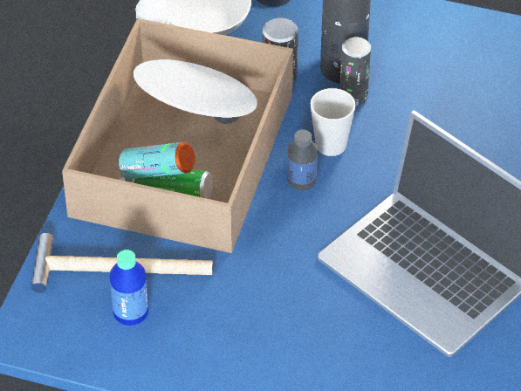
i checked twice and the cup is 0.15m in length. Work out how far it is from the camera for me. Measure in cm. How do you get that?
True size = 15.0 cm (as stated)
Edges: (332, 88), (332, 155)
Apparent size = 155 - 88 = 67 px
Focal length ≈ 1730 px
Depth = focal length × true size / apparent size = 1730 × 15.0 / 67 = 387.3 cm
